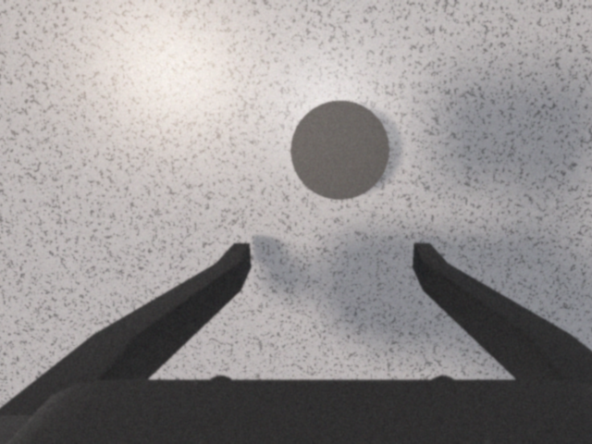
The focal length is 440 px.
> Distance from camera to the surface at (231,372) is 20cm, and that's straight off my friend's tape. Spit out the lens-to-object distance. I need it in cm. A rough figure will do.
20cm
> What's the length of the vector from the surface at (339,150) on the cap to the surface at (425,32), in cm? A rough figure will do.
Roughly 6cm
